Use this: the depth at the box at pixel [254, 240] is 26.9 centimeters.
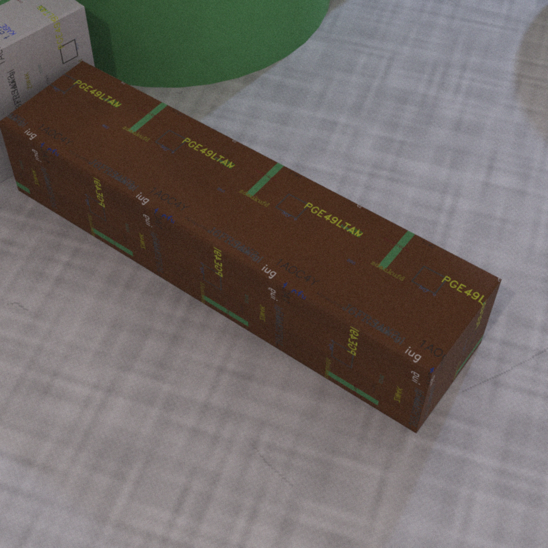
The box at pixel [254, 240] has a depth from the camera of 26.9 centimeters.
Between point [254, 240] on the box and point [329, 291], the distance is 2.8 centimeters.
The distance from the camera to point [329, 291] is 25.8 centimeters.
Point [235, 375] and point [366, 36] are 17.2 centimeters apart.
